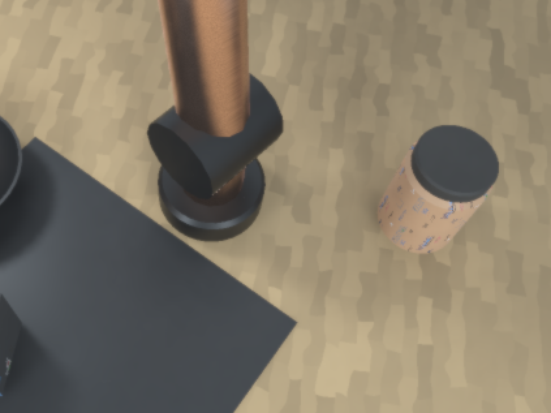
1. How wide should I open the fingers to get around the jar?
0.068 m
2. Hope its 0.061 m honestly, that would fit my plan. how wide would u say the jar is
About 0.068 m across.
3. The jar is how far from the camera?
Estimated at 0.515 m.
